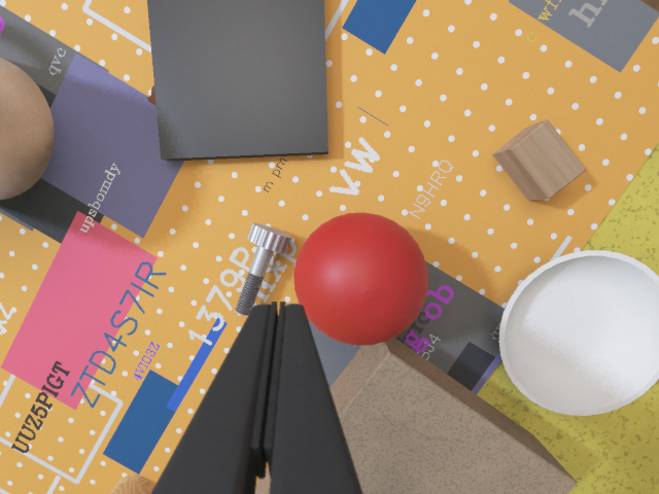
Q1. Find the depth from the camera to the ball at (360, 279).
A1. about 137 mm

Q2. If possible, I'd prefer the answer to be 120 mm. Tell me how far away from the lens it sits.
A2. about 137 mm

